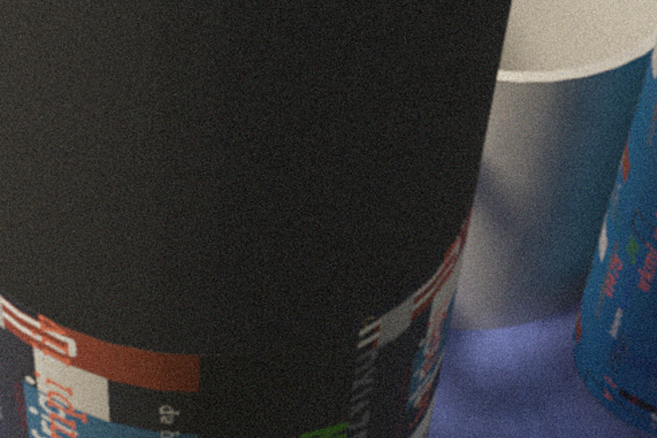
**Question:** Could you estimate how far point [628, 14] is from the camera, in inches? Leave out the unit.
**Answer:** 18

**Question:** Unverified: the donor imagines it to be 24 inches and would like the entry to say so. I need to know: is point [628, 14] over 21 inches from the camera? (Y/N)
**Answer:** N

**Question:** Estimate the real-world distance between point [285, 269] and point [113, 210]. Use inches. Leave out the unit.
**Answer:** 1

